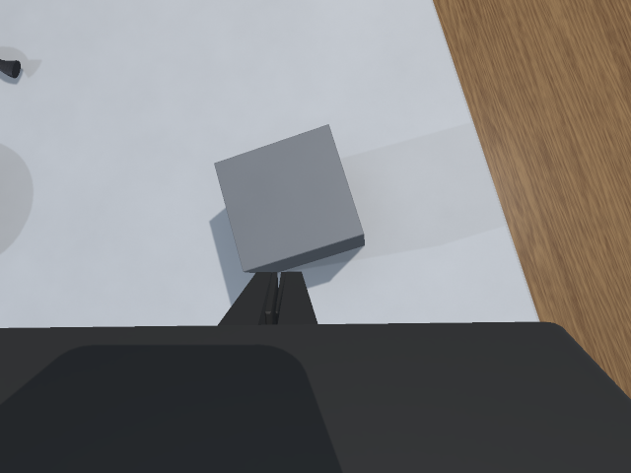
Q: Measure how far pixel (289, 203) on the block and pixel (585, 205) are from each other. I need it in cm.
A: about 96 cm
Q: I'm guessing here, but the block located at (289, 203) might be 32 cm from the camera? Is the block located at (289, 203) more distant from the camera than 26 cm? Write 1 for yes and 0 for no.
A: 0
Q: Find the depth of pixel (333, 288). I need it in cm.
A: about 24 cm
